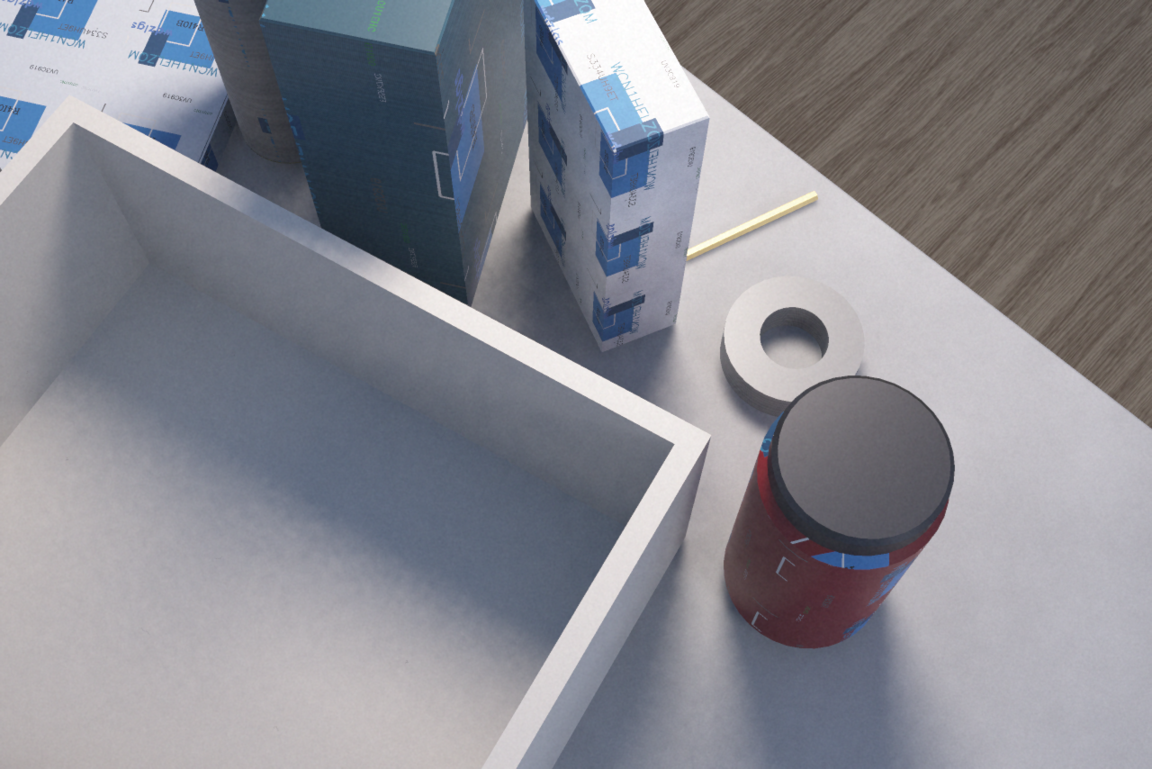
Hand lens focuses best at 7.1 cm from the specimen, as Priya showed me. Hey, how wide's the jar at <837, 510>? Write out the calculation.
Depth ≈ 50.8 cm
Edge pixels: (759, 454), (907, 568)
Apparent span = √((907 - 759)² + (568 - 454)²) = 187 px
Focal length ≈ 1410 px
Physical span = depth × apparent span / focal length = 50.8 × 187 / 1410 = 6.7 cm
